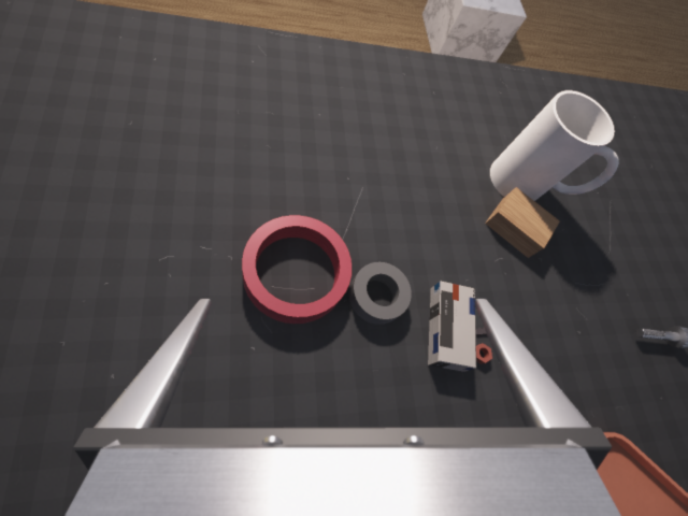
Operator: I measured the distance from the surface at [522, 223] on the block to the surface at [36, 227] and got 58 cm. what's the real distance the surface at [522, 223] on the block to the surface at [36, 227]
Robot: 58 cm.
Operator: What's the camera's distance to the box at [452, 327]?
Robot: 44.2 cm.
